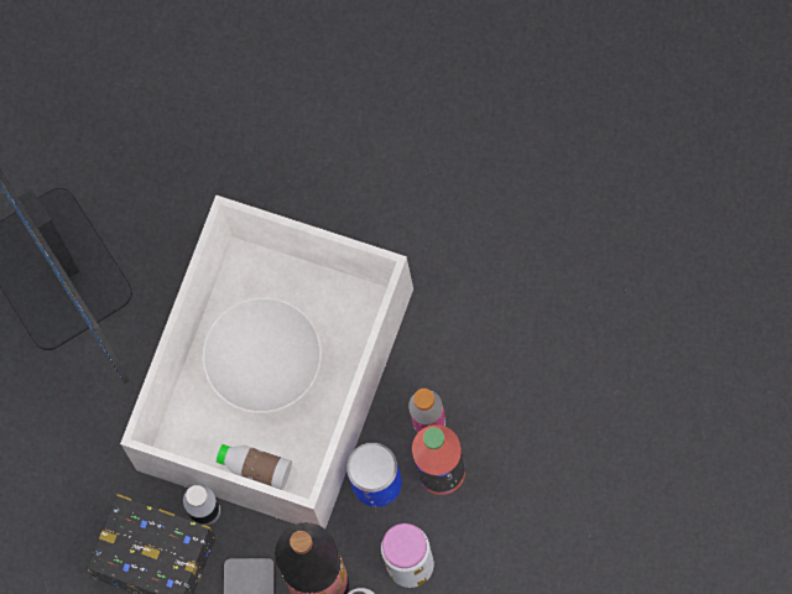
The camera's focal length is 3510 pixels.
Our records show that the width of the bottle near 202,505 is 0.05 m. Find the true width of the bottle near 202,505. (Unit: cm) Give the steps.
True span ≈ 5.0 cm, as given
Answer: 5.0 cm
